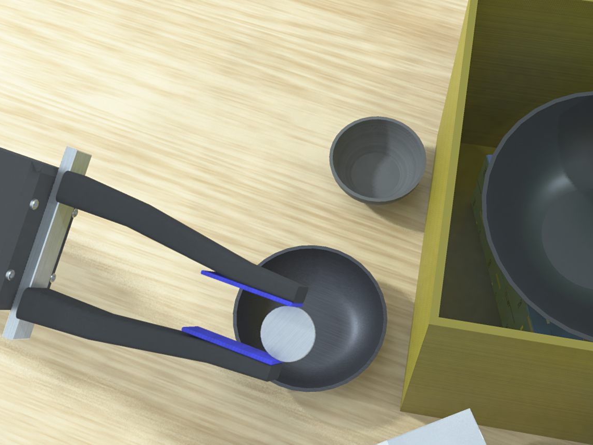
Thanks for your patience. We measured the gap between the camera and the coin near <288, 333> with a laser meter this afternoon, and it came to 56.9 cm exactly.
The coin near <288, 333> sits 56.9 cm from the camera.
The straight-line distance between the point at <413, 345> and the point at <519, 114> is 31.9 cm.
